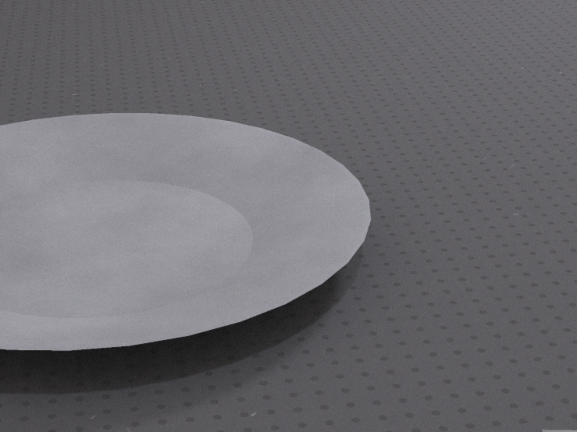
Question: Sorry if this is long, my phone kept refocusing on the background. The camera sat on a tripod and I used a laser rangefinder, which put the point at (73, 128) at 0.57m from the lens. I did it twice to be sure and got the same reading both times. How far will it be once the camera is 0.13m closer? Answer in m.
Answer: 0.44m

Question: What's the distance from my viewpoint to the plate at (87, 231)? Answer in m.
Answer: 0.496m

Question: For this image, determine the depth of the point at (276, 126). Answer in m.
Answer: 0.619m

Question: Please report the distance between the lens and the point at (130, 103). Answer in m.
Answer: 0.652m

